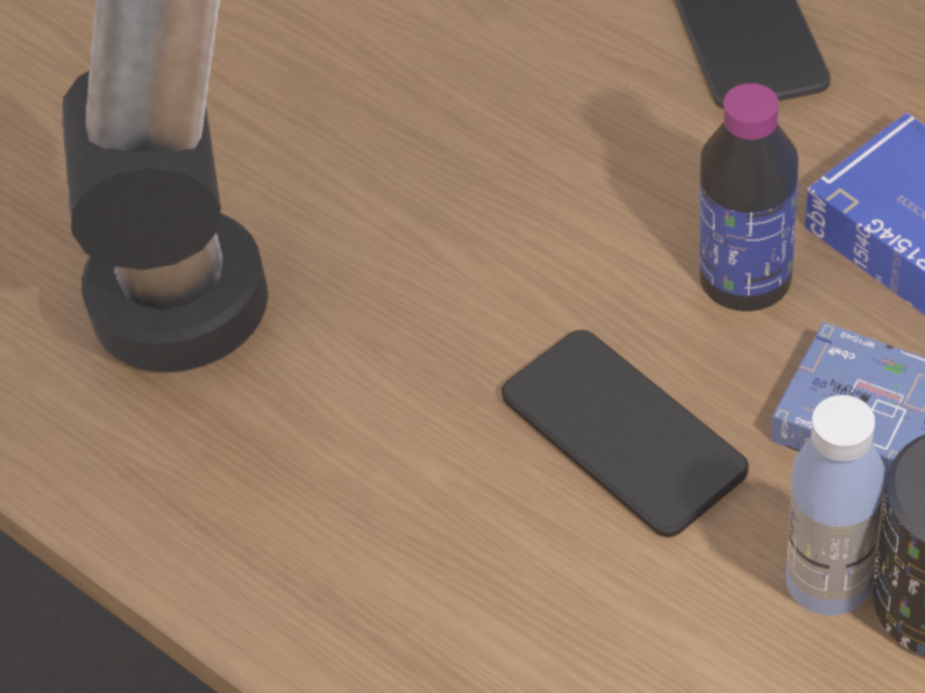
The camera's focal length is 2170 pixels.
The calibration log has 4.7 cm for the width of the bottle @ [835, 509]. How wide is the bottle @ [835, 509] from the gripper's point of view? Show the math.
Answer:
Physical size ≈ 4.7 cm (from the question)
So the width is 4.7 cm.
